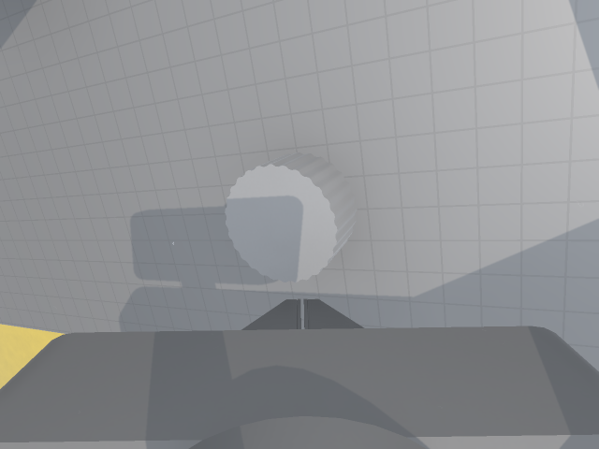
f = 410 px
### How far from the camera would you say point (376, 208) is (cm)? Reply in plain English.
Maybe 14.2 cm.

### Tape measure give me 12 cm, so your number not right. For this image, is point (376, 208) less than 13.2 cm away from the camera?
yes

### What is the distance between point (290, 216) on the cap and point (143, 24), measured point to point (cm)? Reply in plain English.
It comes to 8.2 cm.

